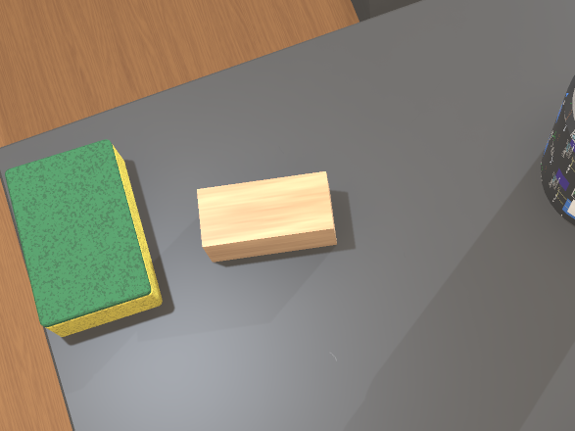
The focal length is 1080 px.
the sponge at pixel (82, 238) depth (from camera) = 0.69 m
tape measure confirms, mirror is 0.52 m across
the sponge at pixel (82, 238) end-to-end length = 0.11 m
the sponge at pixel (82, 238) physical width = 0.07 m
